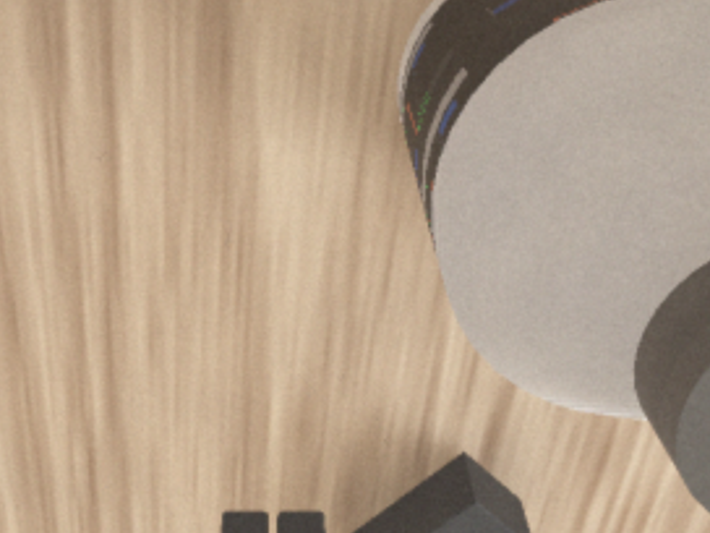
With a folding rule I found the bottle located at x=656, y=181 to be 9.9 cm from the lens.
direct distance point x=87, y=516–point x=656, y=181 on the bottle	25.7 cm.
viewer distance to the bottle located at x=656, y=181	9.9 cm.
